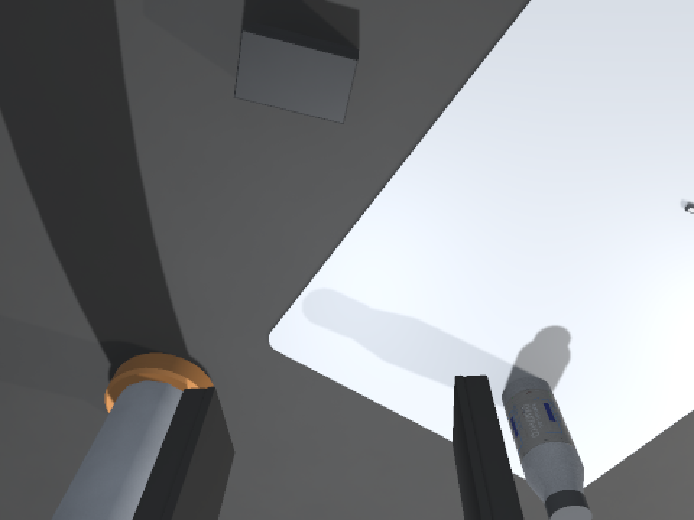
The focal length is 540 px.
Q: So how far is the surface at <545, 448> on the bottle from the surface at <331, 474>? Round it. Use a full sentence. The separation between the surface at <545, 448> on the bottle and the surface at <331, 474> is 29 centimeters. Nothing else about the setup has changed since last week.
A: The direct distance between the surface at <545, 448> on the bottle and the surface at <331, 474> works out to 29 centimeters.
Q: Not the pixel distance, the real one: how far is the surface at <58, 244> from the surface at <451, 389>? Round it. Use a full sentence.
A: Measured in 3D, the distance from the surface at <58, 244> to the surface at <451, 389> is 43 centimeters.
